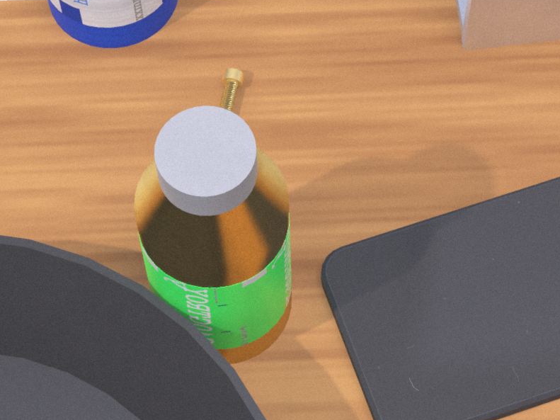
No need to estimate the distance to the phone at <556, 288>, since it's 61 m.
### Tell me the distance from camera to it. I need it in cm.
I think there's been a mix-up: it looks like 61 centimetres, not 61 m.

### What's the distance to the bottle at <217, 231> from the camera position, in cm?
About 52.8 centimetres.

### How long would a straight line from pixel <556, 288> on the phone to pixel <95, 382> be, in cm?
About 16.2 centimetres.

